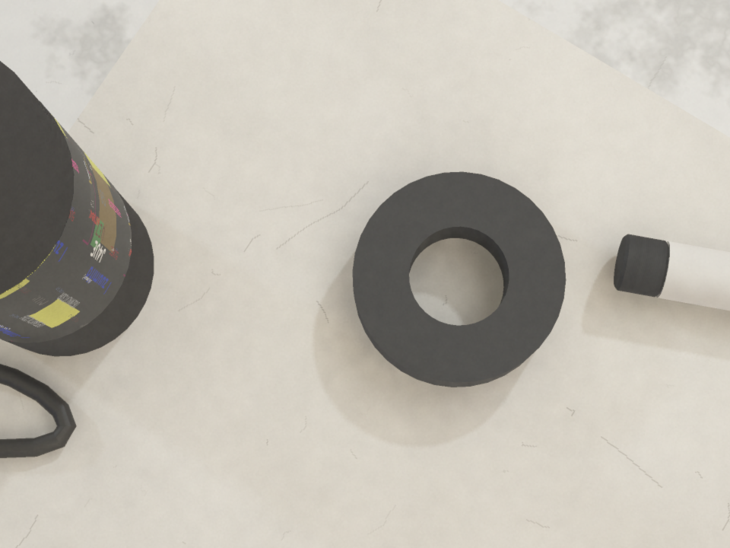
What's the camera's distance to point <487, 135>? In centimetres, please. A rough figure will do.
Approx. 44 cm
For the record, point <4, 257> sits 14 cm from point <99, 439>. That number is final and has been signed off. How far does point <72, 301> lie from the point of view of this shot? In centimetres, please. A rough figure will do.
Approx. 35 cm
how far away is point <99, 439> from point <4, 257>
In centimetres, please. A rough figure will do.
14 cm
